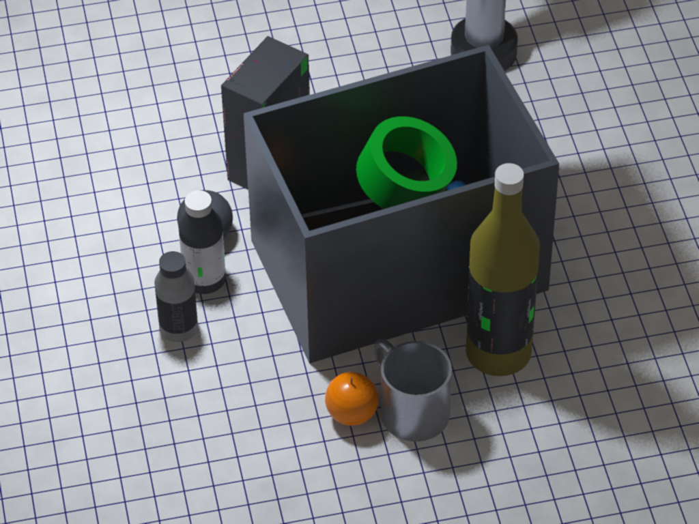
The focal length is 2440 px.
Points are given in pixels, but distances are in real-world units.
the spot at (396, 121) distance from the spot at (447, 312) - 0.2m.
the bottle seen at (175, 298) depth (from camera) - 2.8m.
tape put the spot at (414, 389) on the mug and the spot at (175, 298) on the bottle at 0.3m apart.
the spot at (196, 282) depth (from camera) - 3m.
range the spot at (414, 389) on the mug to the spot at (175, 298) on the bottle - 0.3m.
